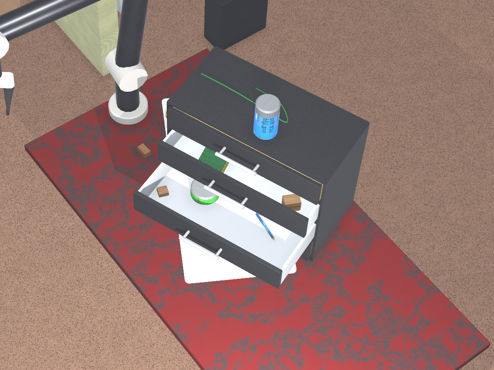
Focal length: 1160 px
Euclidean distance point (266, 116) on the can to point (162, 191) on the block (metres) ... 0.47
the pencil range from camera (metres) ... 3.29
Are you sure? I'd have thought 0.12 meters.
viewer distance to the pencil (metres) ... 3.29
